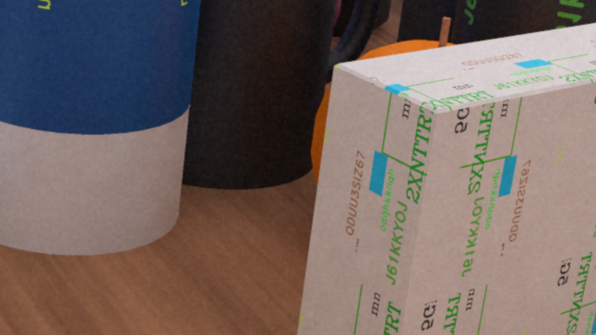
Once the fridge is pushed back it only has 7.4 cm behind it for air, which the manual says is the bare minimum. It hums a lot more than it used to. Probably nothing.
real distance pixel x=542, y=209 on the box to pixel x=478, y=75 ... 4 cm
